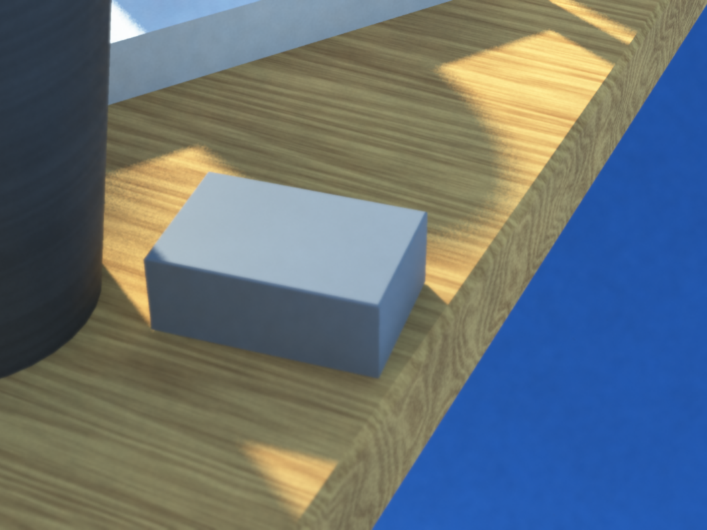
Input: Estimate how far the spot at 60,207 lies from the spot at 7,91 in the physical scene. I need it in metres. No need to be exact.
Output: 0.03 meters
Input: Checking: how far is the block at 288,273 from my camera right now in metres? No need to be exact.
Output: 0.29 meters
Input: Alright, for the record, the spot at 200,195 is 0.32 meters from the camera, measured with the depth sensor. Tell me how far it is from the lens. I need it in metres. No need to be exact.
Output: 0.32 meters
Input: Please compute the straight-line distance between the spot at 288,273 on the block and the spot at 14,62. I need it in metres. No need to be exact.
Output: 0.07 meters
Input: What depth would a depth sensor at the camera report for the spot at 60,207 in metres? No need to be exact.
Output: 0.29 meters
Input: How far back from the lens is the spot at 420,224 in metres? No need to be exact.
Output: 0.31 meters
